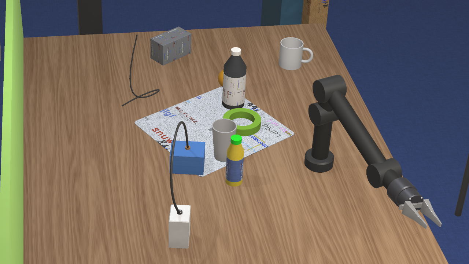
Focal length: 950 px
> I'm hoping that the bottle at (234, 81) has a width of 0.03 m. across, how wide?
About 0.07 m.
